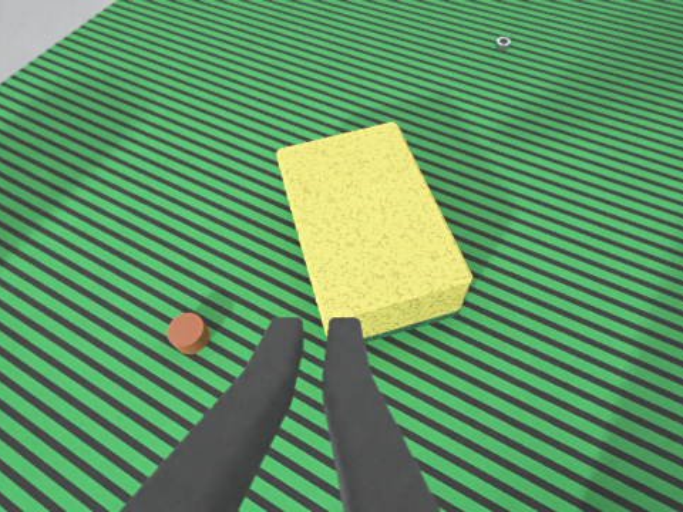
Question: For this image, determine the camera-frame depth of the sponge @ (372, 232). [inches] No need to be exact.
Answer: approximately 9 inches

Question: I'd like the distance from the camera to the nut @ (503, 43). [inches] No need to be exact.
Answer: approximately 14 inches

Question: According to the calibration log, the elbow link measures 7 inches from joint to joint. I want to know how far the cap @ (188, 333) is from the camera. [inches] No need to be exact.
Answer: approximately 9 inches

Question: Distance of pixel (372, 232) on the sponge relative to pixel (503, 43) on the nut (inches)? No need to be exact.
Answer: approximately 9 inches

